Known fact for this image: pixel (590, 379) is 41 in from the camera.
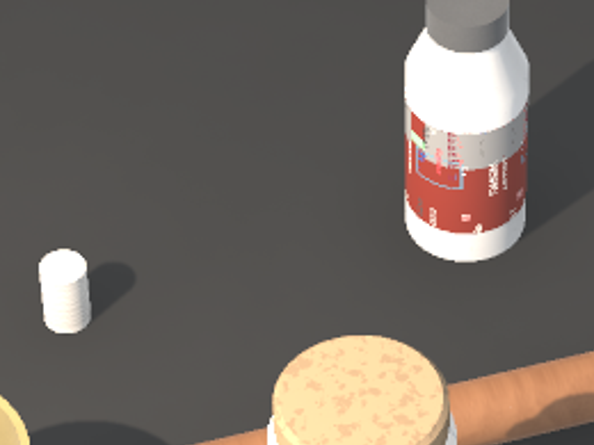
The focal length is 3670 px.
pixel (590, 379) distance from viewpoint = 41 in.
